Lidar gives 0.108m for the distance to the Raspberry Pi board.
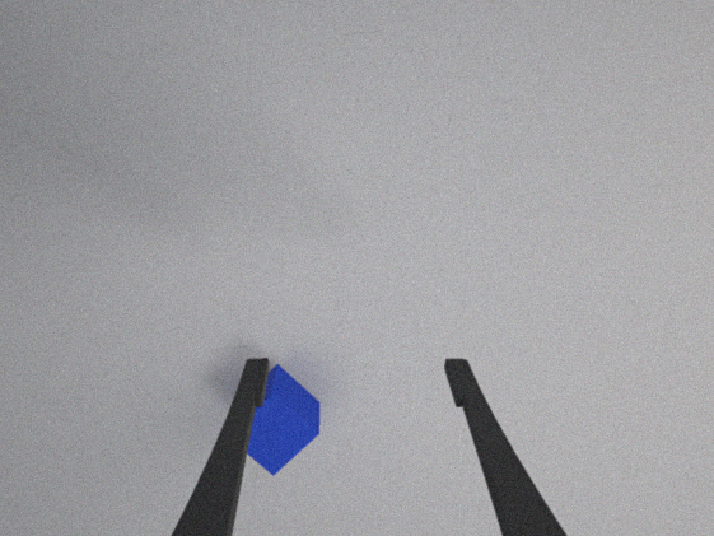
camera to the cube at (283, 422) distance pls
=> 0.209m
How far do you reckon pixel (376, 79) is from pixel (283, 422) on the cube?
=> 0.164m
